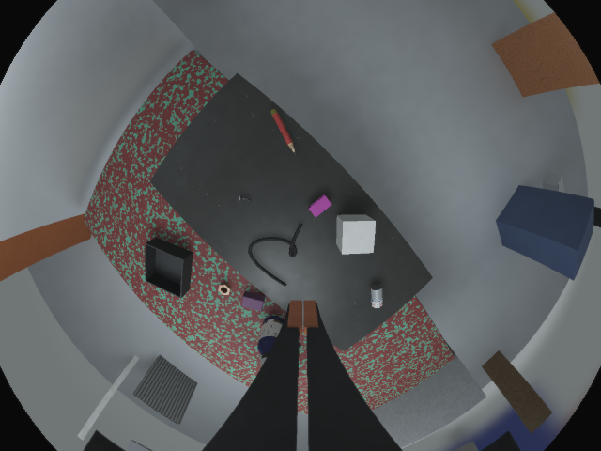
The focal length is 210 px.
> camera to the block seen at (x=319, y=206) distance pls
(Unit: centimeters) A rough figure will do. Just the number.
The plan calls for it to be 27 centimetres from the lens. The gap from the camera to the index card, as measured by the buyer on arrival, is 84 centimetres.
37
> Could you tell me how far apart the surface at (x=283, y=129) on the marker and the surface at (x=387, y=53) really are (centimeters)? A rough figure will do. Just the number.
113
